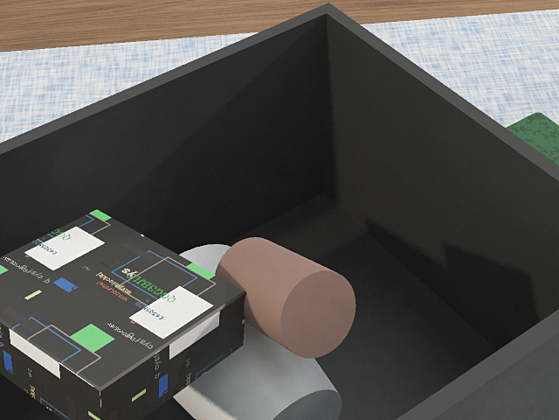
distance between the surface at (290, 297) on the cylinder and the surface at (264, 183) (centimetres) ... 16.2
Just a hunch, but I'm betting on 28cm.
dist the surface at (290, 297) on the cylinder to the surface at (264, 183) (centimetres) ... 16.2
